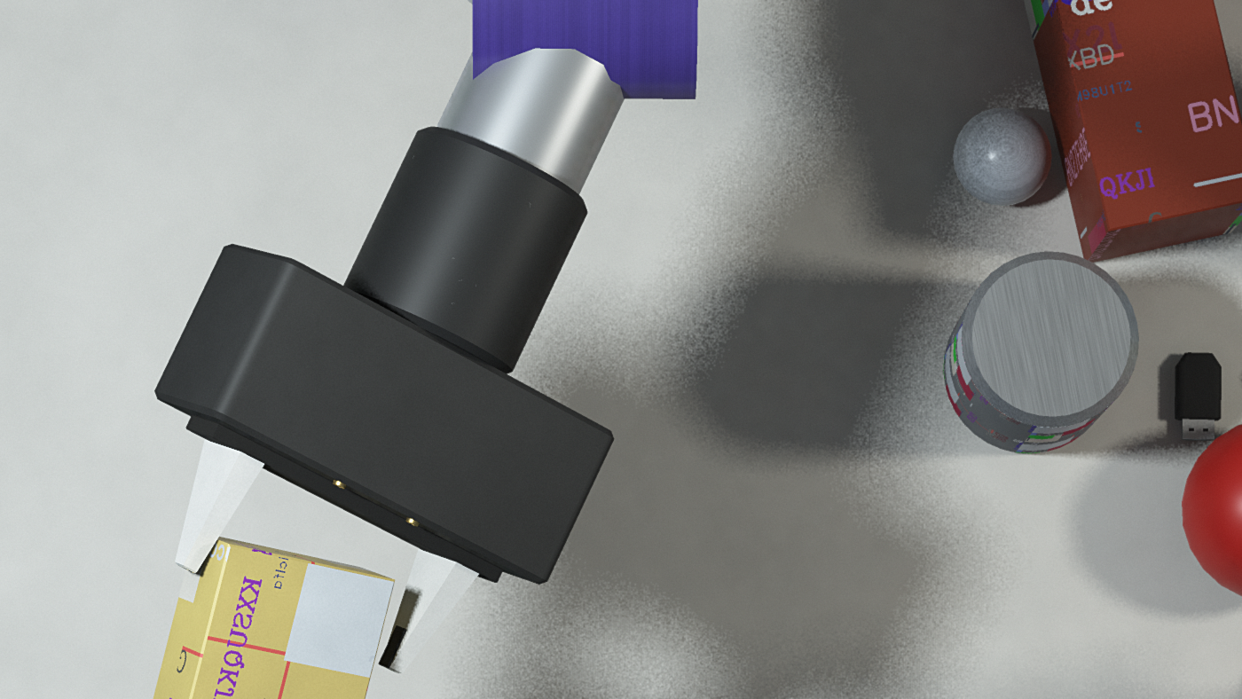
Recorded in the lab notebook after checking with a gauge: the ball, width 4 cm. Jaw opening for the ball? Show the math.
Real span = 4.0 cm (from the question)
No estimate is needed, so the answer is 4.0 cm.
